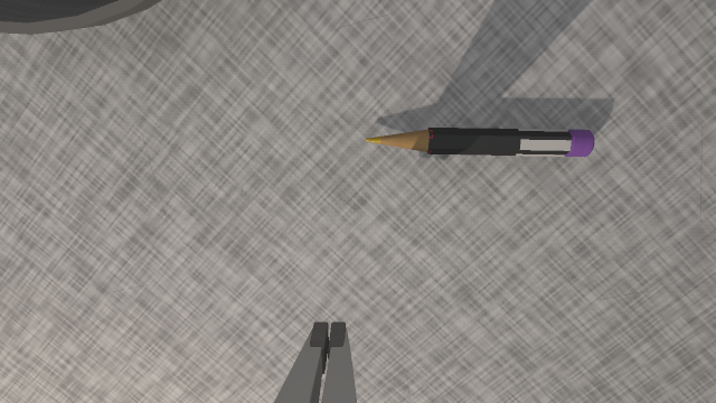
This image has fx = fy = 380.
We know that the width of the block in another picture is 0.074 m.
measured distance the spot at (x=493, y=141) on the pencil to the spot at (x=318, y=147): 0.069 m
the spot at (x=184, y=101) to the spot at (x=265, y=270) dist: 0.08 m
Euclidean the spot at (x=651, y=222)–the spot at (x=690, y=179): 0.021 m
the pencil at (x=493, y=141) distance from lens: 0.142 m
